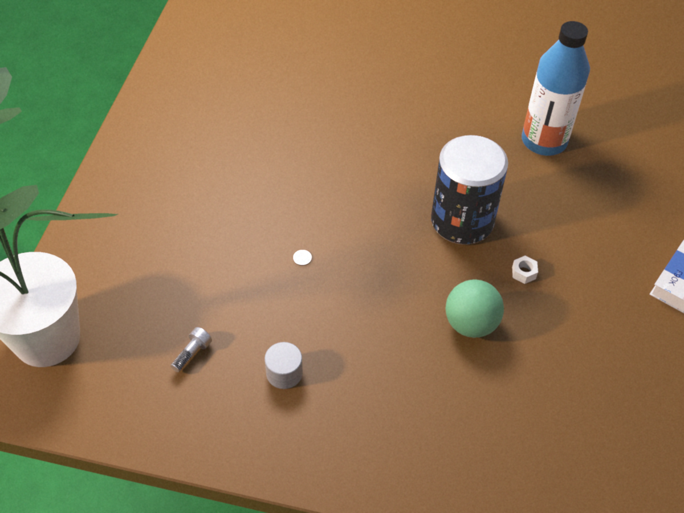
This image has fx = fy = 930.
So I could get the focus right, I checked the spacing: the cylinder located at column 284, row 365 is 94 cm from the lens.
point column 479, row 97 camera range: 121.7 cm
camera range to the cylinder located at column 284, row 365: 94 cm
